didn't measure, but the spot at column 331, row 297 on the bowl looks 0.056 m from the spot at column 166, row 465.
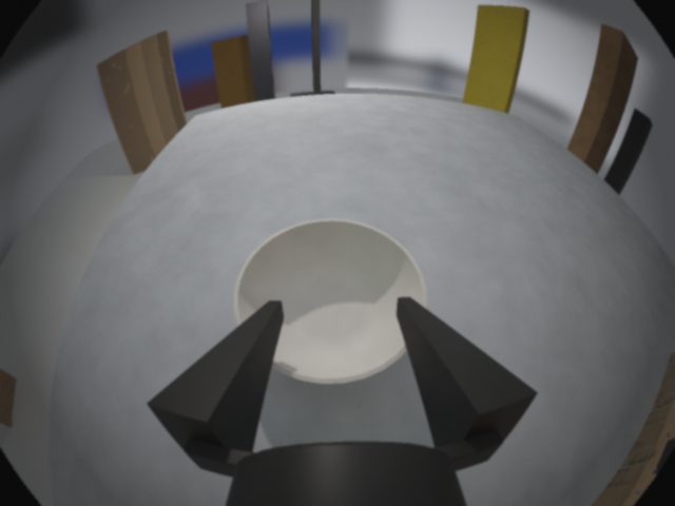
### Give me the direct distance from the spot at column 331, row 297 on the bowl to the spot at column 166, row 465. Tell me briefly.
About 0.202 m apart.

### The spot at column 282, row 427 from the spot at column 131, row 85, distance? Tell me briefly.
approx 2.441 m

